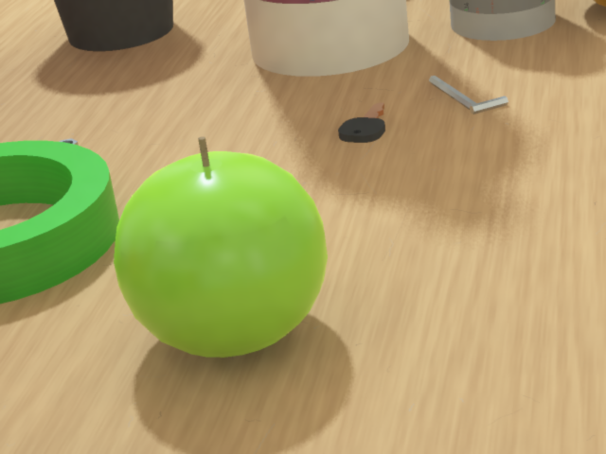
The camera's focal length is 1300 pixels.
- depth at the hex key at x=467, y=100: 62.5 cm
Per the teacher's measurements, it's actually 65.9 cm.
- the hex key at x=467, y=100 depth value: 65.9 cm
